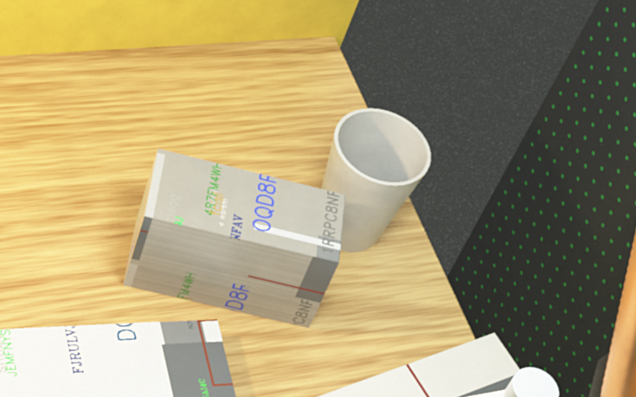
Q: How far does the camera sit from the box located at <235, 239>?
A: ~1.31 meters
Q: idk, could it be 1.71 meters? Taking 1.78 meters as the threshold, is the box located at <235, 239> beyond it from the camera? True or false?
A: False
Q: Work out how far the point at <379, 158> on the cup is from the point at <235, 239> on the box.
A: ~0.2 meters
